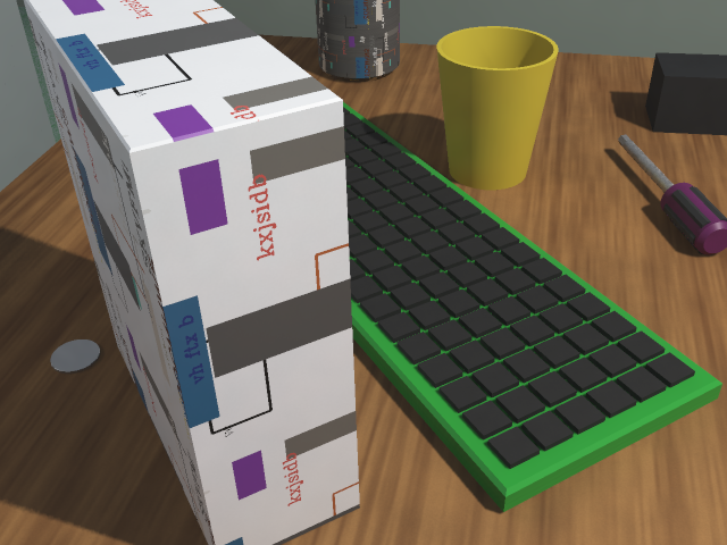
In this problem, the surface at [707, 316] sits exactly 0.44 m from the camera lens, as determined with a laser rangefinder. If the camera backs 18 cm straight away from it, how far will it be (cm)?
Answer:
62
